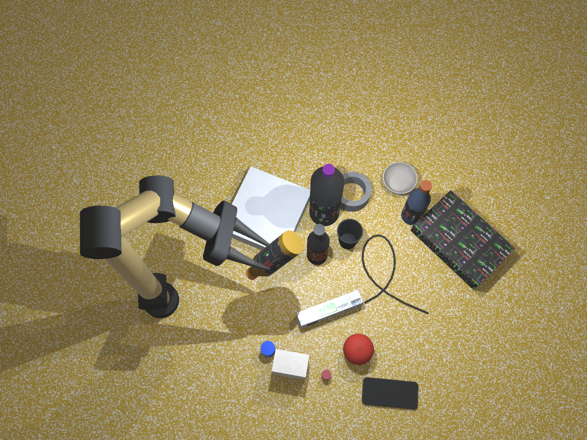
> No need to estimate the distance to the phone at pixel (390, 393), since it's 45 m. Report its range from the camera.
About 1.67 m, going by the photo. Is 45 m a typo?
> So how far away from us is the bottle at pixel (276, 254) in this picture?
I'd say 1.43 m.
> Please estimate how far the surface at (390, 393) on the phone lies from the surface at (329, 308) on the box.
About 0.27 m.
